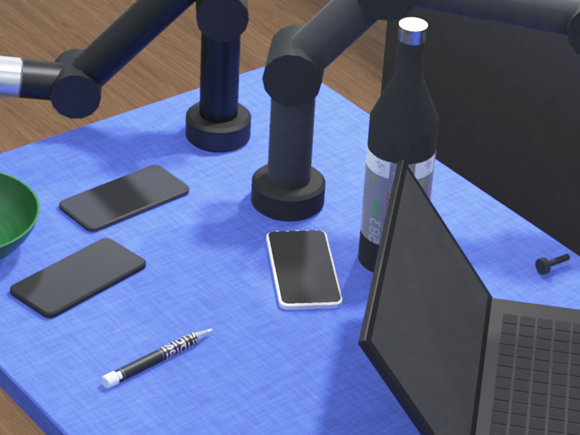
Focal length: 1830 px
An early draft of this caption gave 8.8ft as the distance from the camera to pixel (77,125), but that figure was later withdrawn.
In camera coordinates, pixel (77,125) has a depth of 11.9ft.
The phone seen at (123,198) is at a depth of 7.1ft.
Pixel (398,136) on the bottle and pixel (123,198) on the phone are 1.2ft apart.
